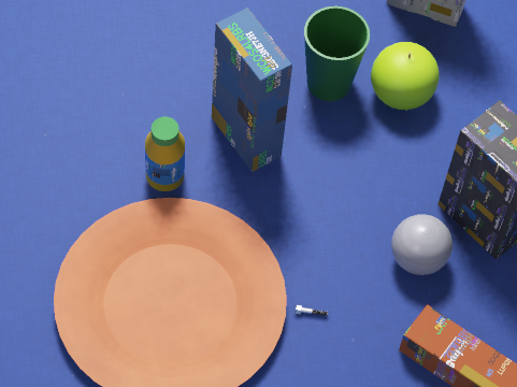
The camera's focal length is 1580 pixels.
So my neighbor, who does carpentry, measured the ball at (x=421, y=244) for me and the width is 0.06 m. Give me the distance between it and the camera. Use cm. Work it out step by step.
Actual size = 6.0 cm (from the question)
Edges: (400, 266), (443, 223)
Size in pixels = √((443 − 400)² + (266 − 223)²) = 61 px
Distance from the camera = focal length × actual size ÷ size in pixels = 1580 × 6.0 ÷ 61 = 155.4 cm
